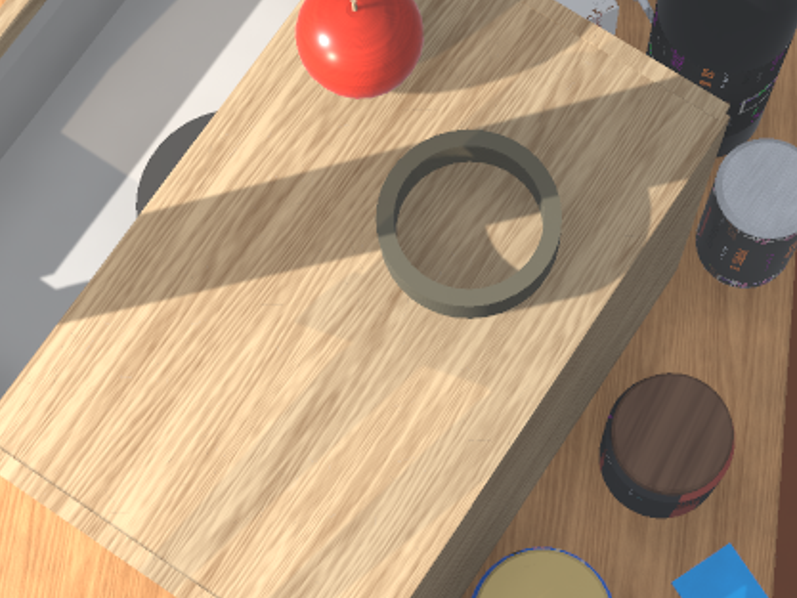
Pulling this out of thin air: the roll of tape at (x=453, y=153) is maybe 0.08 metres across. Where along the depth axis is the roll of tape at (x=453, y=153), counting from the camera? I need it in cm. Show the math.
Real size ≈ 9.2 cm
Endpoints: (377, 224), (560, 224)
Size in the image = 560 - 377 = 183 px
Focal length ≈ 1740 px
Depth = focal length · real size / size in the image = 1740 · 9.2 / 183 = 87.5 cm
